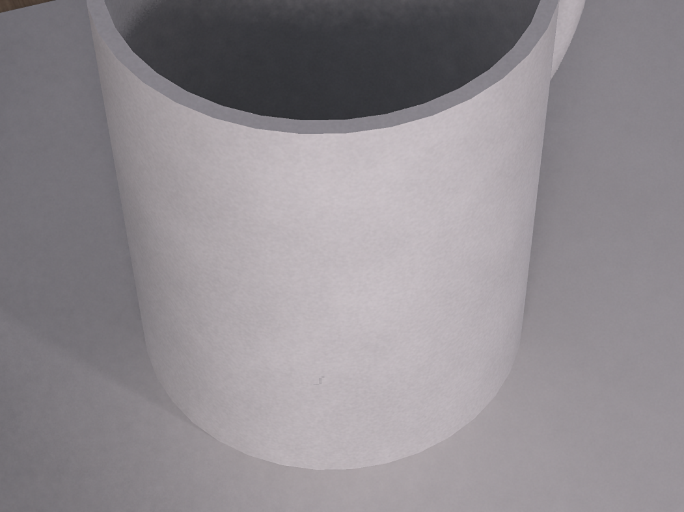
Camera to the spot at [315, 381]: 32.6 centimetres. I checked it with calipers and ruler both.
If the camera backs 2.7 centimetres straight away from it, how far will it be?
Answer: 35.3 centimetres.
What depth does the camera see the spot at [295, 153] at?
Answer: Approx. 27.7 centimetres.
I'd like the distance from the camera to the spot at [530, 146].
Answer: Approx. 30.7 centimetres.
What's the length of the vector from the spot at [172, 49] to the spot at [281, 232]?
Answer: Approx. 7 centimetres.
